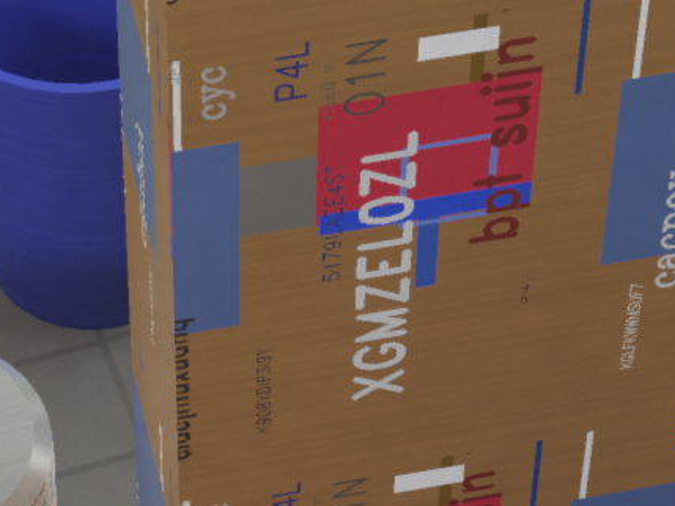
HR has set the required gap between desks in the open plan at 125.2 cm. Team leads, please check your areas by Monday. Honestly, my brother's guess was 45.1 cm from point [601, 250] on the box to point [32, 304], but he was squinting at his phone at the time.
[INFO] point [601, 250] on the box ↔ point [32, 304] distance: 31.2 cm
